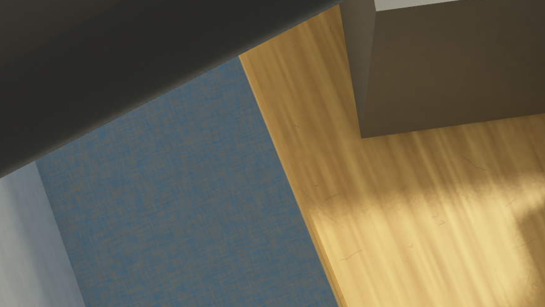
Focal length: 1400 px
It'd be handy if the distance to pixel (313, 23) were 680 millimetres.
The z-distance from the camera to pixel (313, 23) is 773 millimetres.
